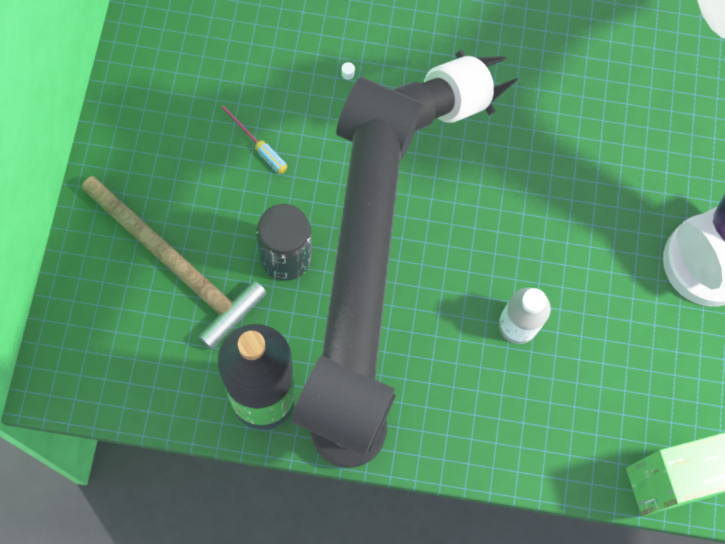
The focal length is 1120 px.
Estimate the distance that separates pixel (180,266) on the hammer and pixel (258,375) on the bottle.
About 0.34 metres apart.

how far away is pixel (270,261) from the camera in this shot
The camera is 1.53 metres from pixel (270,261).

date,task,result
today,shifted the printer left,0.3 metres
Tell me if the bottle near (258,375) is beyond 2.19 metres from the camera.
no

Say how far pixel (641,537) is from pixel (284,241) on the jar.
It comes to 1.05 metres.

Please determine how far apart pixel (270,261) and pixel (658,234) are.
About 0.57 metres apart.

